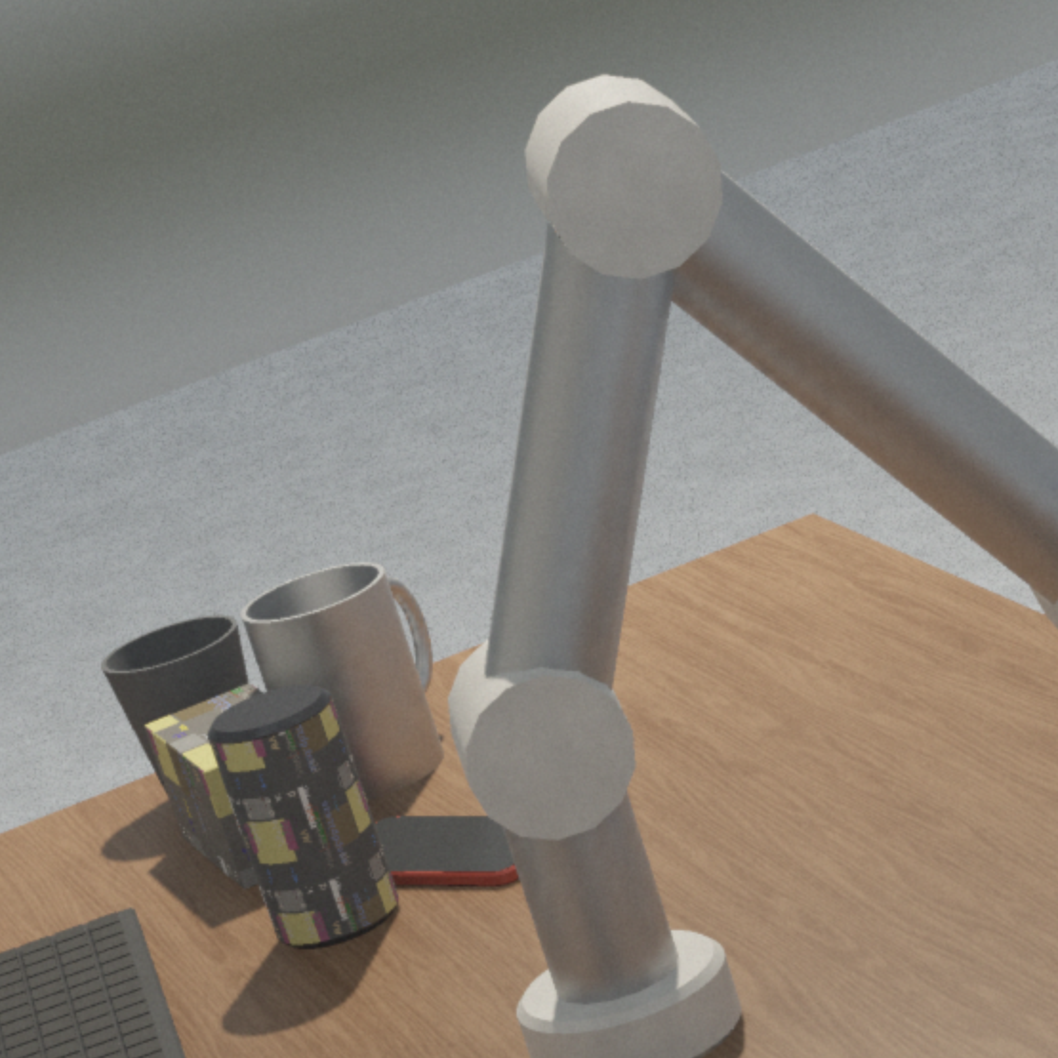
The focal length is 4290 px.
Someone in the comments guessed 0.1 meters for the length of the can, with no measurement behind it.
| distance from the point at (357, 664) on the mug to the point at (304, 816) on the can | 0.22 meters |
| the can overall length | 0.13 meters |
